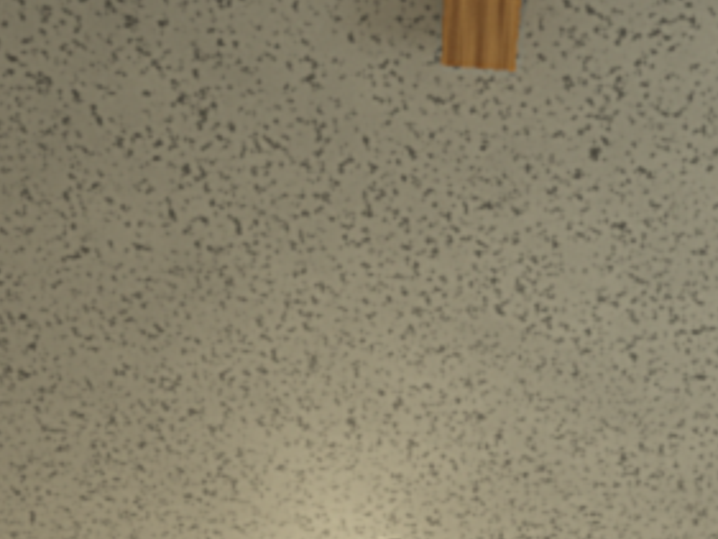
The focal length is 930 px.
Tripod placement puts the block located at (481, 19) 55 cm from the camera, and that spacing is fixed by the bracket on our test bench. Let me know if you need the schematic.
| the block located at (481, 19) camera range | 55 cm. |
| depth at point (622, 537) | 84.6 cm. |
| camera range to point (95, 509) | 90.2 cm. |
